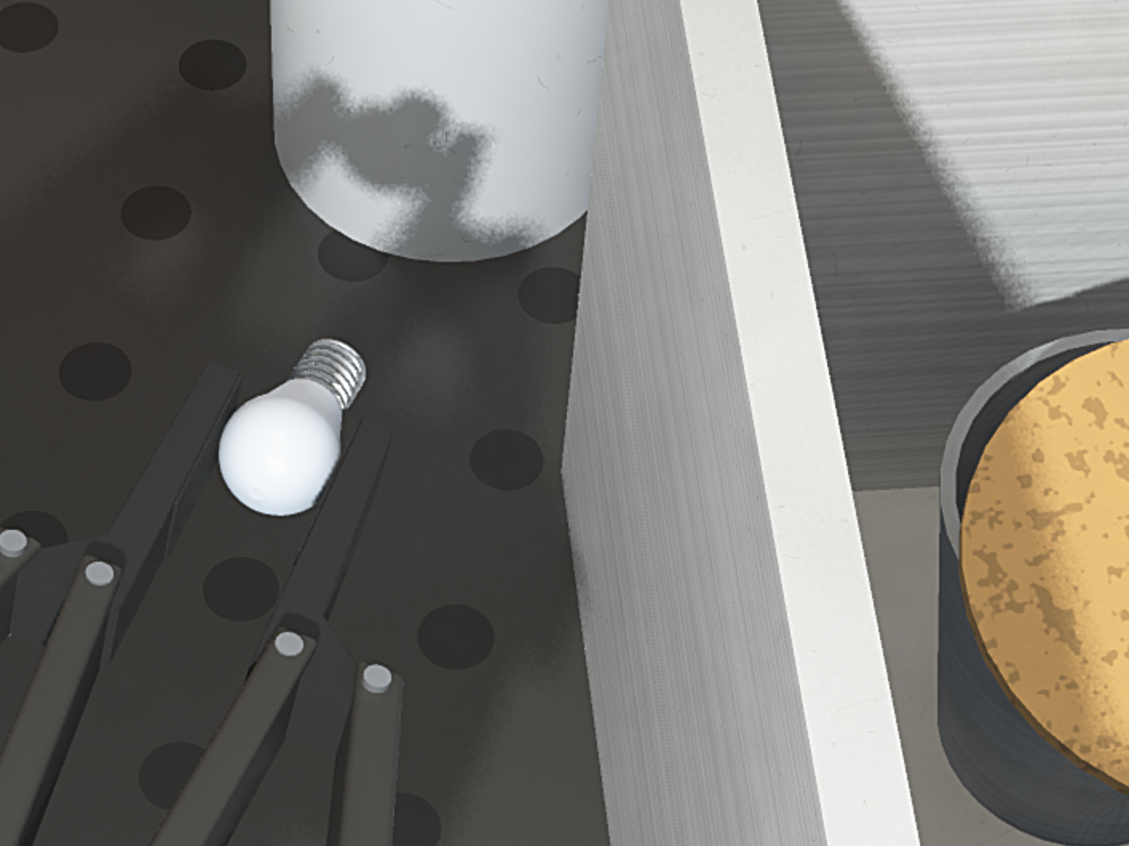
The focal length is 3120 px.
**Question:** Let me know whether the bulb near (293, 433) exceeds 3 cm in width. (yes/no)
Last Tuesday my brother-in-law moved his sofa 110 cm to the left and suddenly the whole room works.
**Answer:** No.

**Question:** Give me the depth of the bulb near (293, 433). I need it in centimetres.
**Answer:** 52.9 cm.

